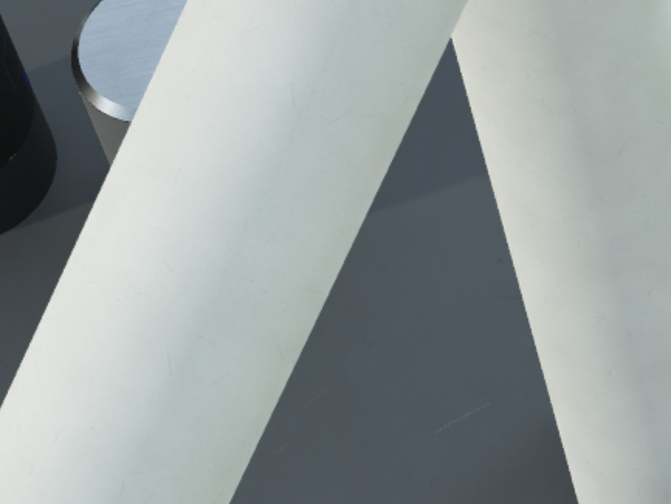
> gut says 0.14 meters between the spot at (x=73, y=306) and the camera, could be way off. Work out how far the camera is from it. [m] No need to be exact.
Estimated at 0.82 meters.
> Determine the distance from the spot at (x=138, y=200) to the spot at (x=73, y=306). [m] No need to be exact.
That's roughly 0.03 meters.
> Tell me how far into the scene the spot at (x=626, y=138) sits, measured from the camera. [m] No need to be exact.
Estimated at 0.91 meters.
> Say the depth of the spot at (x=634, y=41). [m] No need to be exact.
Roughly 0.88 meters from the viewpoint.
